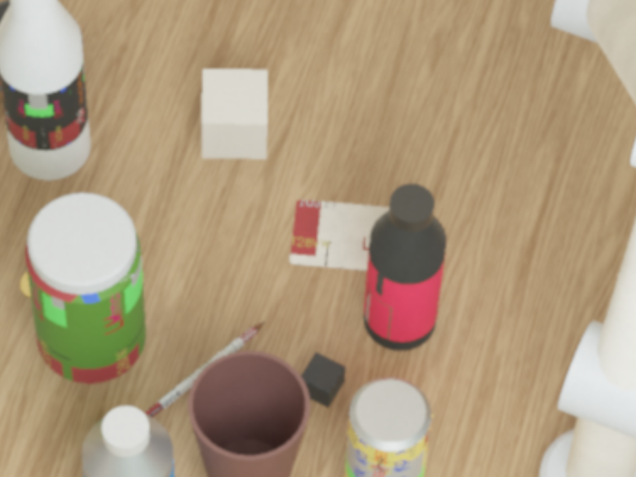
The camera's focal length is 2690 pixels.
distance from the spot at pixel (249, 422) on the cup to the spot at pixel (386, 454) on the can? ~0.5 feet.
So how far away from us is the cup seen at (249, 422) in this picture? ~6.1 feet.
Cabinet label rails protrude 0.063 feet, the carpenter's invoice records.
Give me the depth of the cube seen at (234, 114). ~6.4 feet.
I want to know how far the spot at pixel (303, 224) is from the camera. ~6.4 feet.
